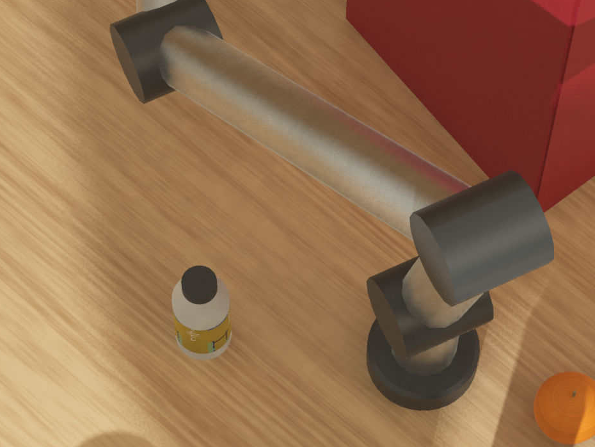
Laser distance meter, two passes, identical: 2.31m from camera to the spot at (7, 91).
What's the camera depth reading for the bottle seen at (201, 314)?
2.11m.
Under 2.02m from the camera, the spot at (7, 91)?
no
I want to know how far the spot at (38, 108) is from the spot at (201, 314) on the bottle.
It comes to 0.31m.
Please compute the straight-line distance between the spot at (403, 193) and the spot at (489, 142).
0.37m
